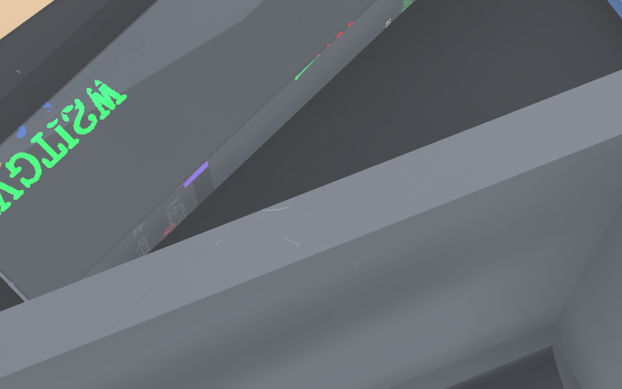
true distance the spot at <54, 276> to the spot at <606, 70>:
18.6 cm
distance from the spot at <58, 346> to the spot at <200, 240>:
3.4 cm
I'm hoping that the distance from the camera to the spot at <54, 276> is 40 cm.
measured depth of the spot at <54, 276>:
57.1 cm
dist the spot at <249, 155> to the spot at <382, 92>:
4.7 cm
